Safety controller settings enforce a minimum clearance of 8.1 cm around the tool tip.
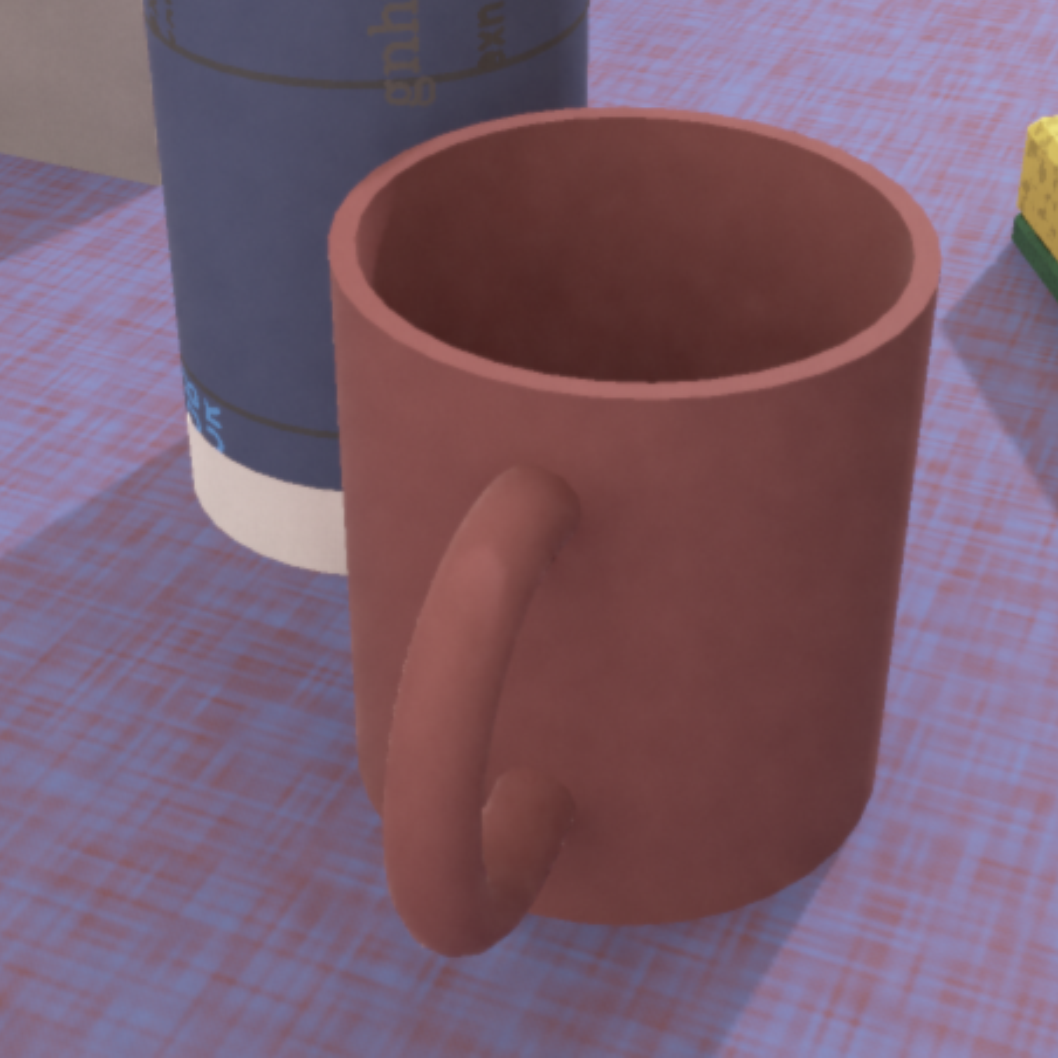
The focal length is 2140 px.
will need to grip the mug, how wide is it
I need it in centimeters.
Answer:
About 6.5 cm across.
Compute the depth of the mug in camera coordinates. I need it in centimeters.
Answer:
That's 22.3 cm.
